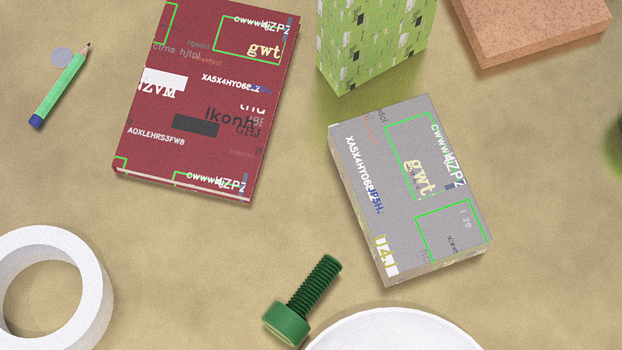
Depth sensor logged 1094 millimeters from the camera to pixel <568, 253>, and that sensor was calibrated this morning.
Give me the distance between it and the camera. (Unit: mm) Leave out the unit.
1094

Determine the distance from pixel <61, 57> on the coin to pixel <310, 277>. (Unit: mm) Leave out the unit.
398

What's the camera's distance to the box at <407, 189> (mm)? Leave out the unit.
1066

